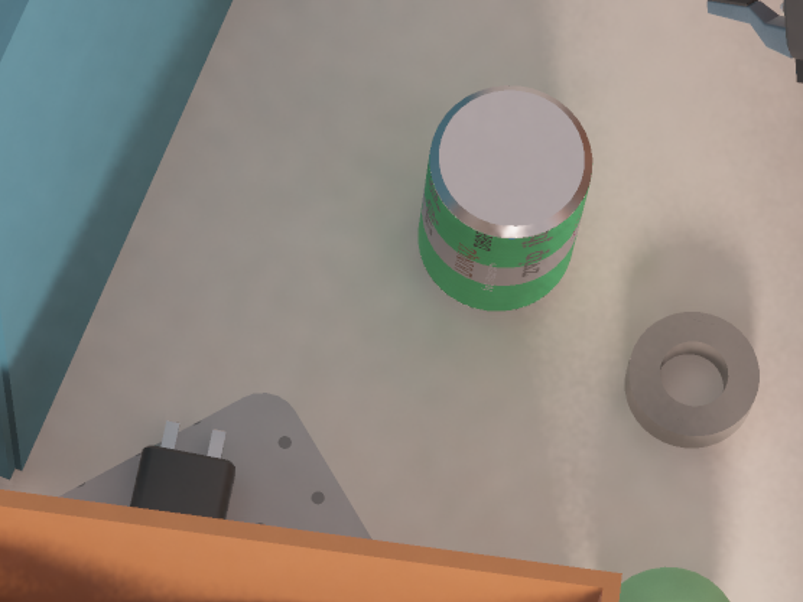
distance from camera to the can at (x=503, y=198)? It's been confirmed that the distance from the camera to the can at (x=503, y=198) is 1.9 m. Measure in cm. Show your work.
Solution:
Distance from the camera = 190.0 cm, as given
There's nothing to calculate: the depth is 190.0 cm.
